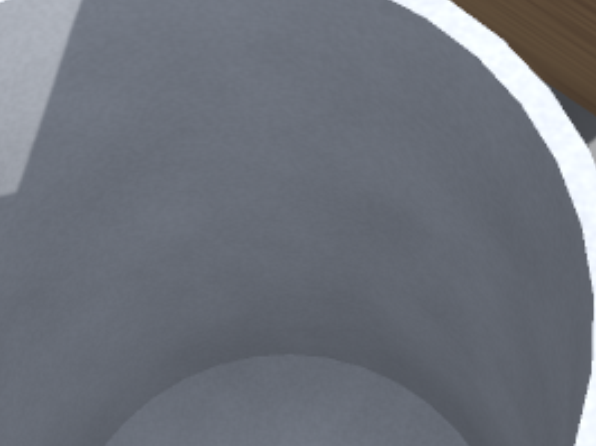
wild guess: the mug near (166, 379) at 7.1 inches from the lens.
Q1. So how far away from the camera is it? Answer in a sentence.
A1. It's 8.4 inches away.

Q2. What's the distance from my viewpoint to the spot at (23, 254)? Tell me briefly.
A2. Estimated at 6.2 inches.

